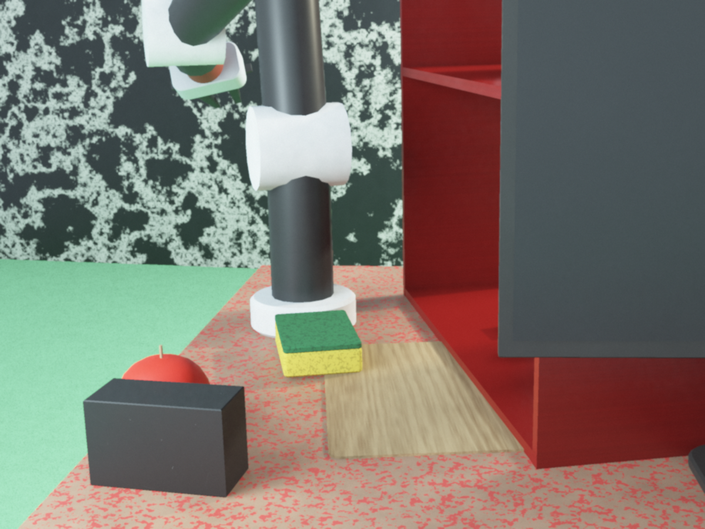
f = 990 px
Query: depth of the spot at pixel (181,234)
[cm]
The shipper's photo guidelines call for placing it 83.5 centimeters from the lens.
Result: ~434.5 centimeters.
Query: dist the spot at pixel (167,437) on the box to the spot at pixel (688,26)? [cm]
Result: ~43.4 centimeters.
